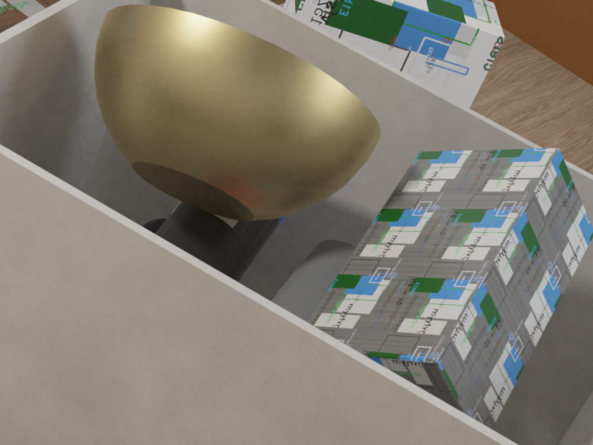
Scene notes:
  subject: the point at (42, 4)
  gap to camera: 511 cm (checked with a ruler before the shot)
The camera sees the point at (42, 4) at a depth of 511 cm.
